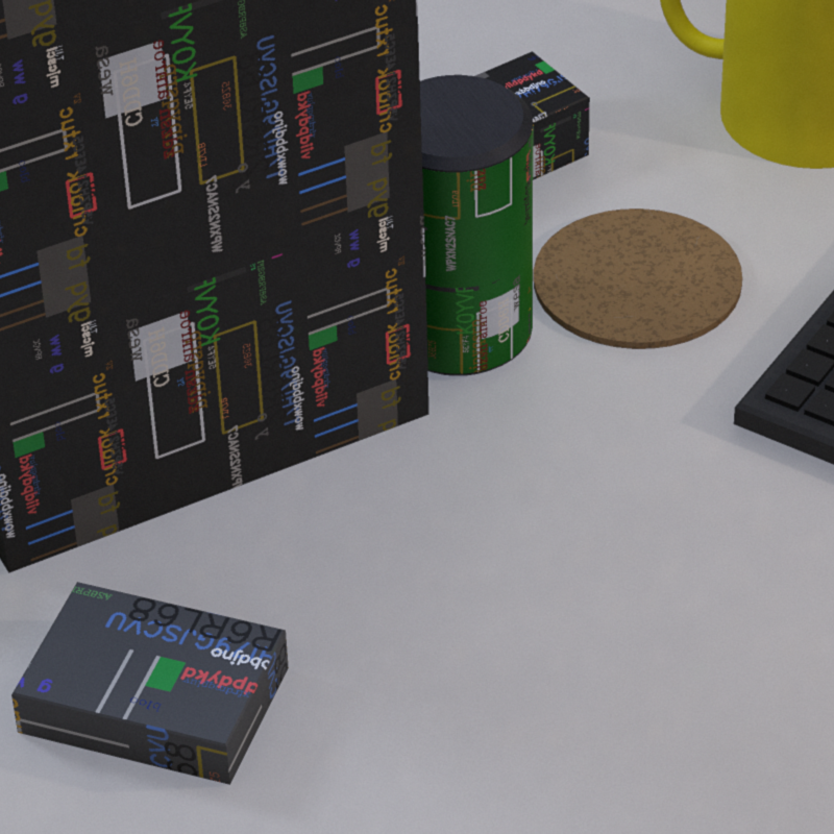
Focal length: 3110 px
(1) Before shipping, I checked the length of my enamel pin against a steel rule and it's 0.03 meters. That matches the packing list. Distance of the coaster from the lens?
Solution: 1.42 meters
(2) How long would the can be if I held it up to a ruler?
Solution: 0.13 meters
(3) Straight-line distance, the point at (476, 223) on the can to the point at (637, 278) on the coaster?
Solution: 0.13 meters
